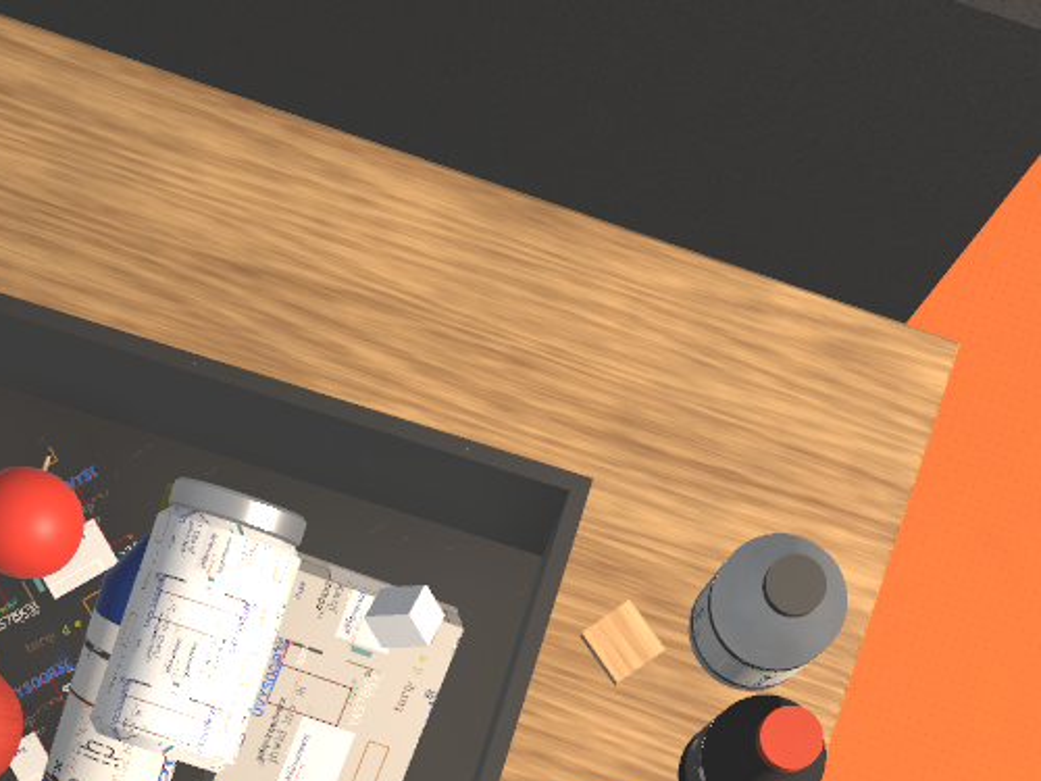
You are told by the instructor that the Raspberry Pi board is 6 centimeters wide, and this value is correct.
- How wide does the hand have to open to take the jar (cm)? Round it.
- 7 centimeters.
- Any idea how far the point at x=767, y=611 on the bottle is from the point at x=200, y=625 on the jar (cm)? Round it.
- 28 centimeters.
